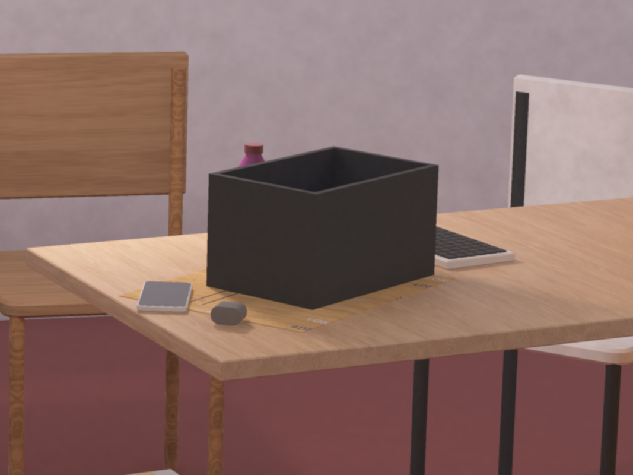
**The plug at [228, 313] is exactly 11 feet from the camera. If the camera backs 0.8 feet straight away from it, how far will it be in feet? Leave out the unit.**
11.8

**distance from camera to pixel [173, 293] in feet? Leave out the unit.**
11.4

